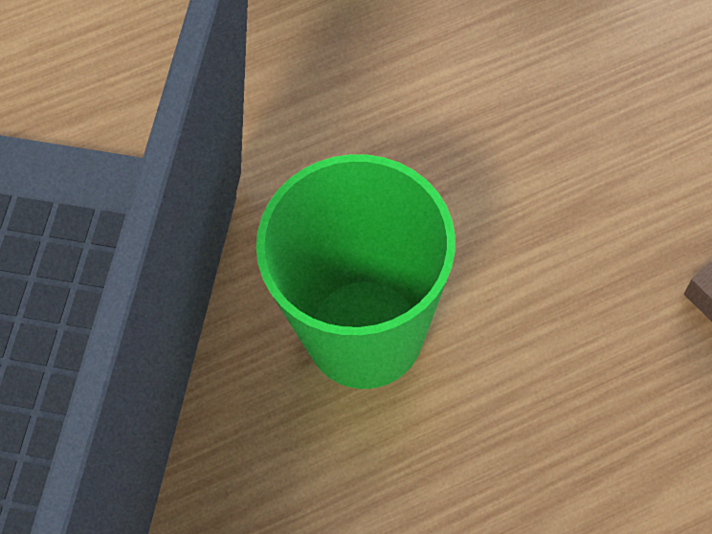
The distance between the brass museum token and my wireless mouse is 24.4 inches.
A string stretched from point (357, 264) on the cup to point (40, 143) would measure 6.2 inches.
